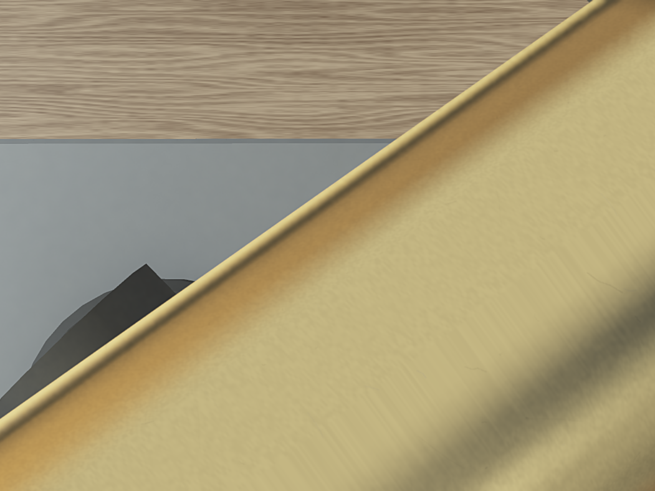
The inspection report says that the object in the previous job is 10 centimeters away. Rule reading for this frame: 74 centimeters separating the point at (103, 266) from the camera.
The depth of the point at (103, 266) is 74 centimeters.
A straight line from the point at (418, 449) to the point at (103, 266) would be 50.9 centimeters long.
